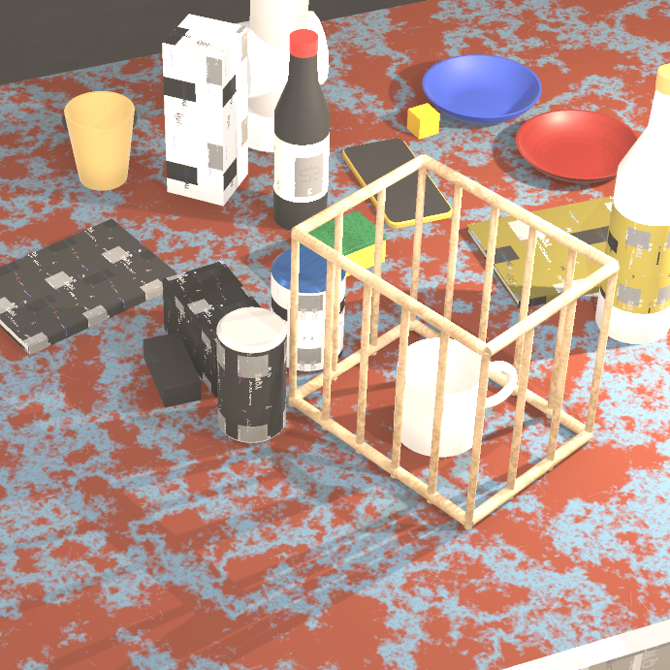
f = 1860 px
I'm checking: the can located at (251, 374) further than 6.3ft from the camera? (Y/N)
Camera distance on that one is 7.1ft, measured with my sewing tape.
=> Y
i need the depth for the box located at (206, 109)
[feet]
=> approximately 8.3ft
